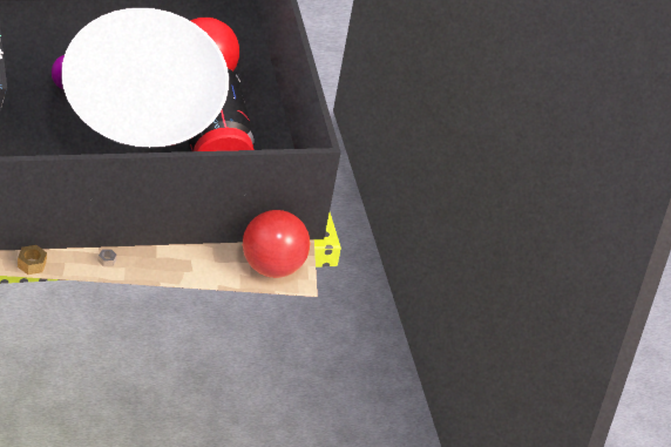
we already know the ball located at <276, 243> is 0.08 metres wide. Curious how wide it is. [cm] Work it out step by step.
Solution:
Real size = 8.0 cm (as stated)
Answer: 8.0 cm
